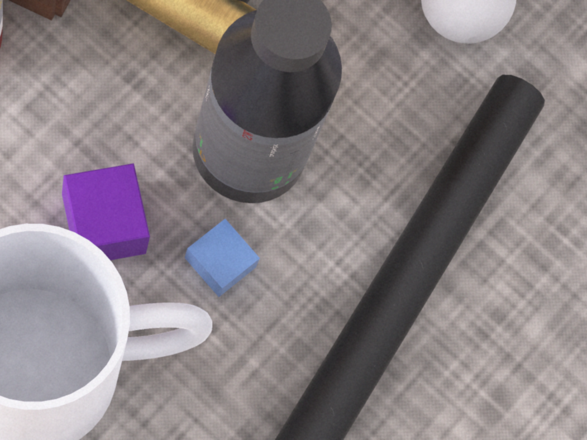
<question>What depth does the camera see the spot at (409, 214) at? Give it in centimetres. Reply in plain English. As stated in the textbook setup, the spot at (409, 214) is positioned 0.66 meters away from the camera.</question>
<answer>It's 66 cm away.</answer>
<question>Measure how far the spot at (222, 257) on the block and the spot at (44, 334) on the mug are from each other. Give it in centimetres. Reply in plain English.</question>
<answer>I get 6.2 cm.</answer>
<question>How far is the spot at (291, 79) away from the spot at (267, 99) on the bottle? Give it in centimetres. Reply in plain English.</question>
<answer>1.1 cm</answer>
